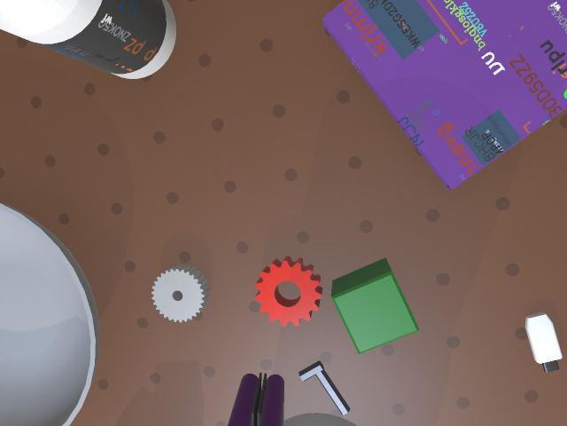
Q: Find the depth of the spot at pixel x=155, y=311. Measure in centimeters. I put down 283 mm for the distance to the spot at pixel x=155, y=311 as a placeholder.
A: Approximately 28 cm.
